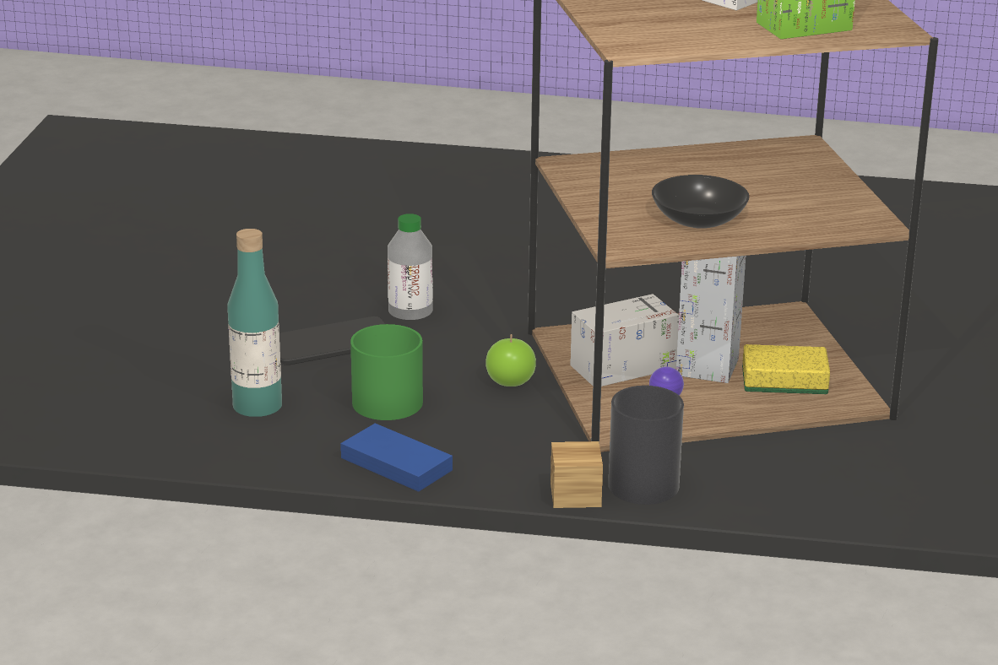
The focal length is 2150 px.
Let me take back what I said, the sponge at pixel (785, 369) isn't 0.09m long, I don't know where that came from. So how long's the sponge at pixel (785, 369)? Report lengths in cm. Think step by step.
Depth ~ 267.8 cm
Endpoints: (742, 367), (829, 370)
Size in the image = sqrt((829 - 742)**2 + (370 - 367)**2) = 87 px
True size = depth * size in the image / focal length = 267.8 * 87 / 2150 = 10.8 cm
